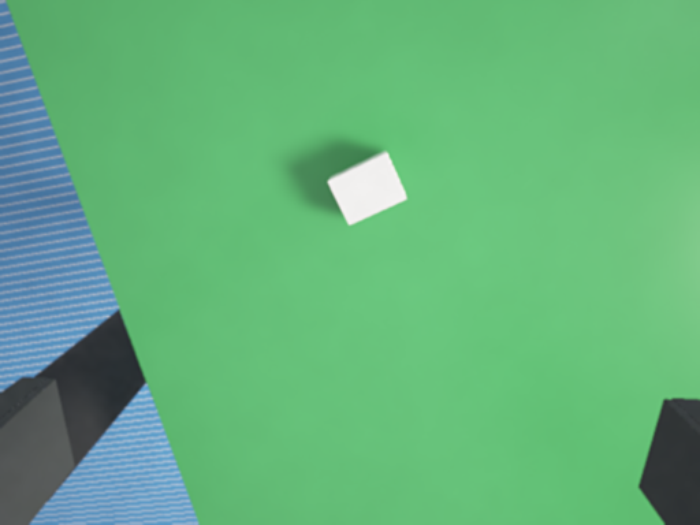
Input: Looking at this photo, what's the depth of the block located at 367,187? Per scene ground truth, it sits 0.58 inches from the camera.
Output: About 11.5 inches, going by the photo. Is 0.58 inches a typo?
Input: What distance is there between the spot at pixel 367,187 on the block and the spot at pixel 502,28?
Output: 4.9 inches
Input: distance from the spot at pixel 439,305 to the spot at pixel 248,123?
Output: 7.2 inches
